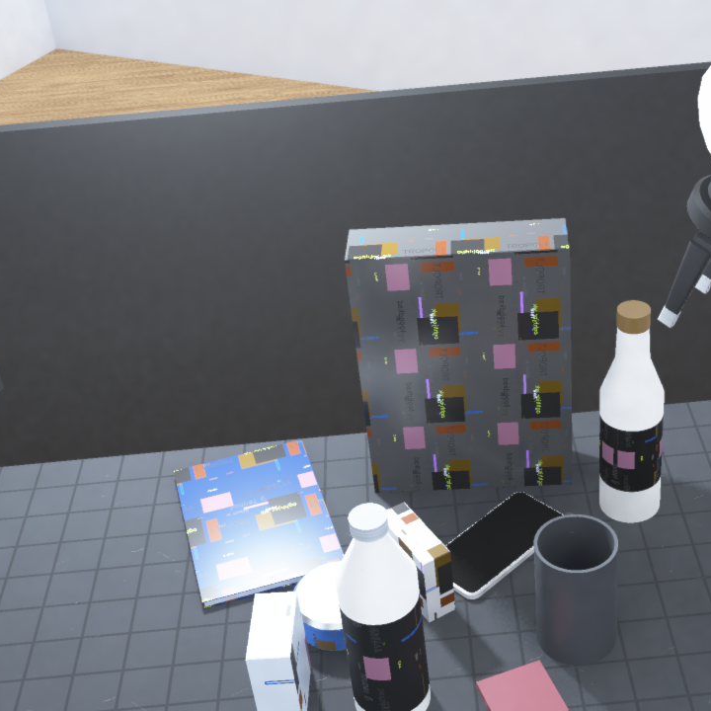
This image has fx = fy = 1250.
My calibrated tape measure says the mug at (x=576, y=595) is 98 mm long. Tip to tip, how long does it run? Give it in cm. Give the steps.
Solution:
Actual span ≈ 9.8 cm (from the question)
So the length is 9.8 cm.
